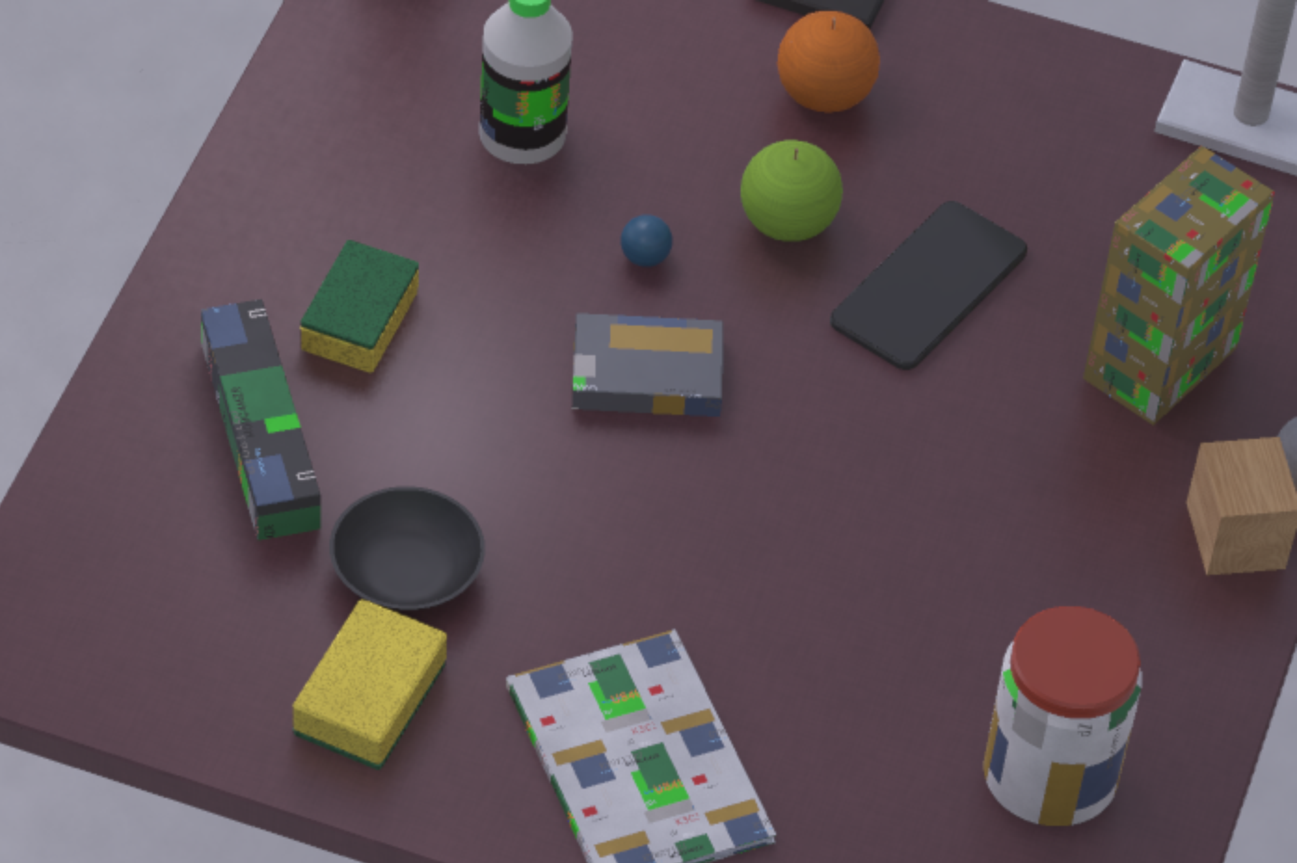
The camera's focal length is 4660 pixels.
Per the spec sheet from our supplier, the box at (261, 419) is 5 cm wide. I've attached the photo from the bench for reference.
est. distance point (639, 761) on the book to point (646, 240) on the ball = 43 cm
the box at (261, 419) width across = 5 cm
